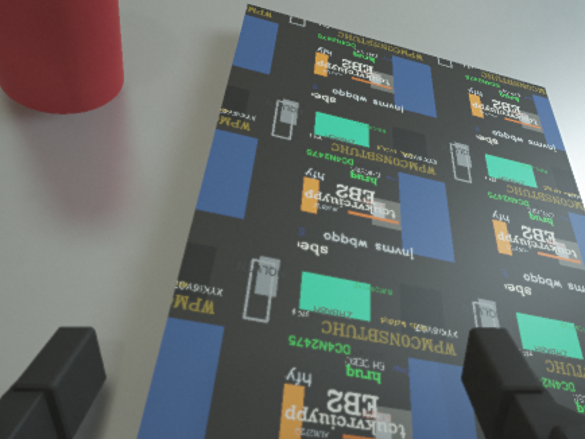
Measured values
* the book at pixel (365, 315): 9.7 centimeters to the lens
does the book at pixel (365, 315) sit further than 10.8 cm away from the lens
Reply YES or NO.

NO

